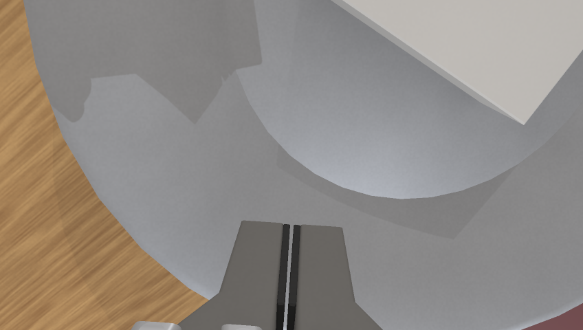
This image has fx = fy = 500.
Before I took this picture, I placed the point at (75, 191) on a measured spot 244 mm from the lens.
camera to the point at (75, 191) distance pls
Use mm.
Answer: 244 mm
